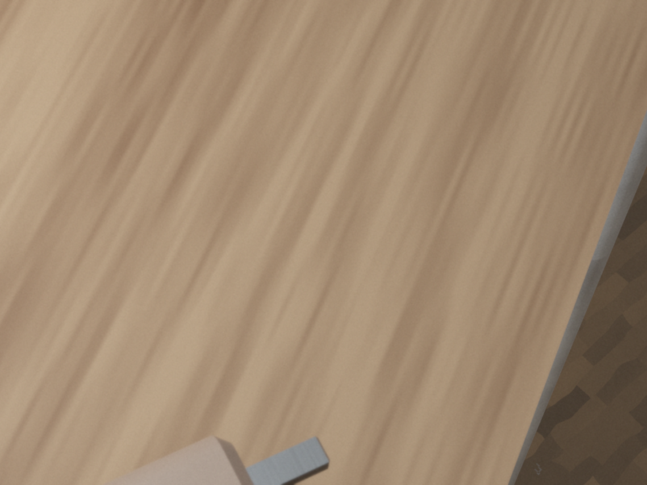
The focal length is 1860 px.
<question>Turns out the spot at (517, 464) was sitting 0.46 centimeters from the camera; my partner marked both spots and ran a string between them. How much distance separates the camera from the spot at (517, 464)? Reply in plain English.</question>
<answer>I think there's been a mix-up: it looks like 95.8 centimeters, not 0.46 centimeters.</answer>
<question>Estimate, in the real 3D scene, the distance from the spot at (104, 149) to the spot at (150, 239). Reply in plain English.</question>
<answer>2.6 centimeters</answer>
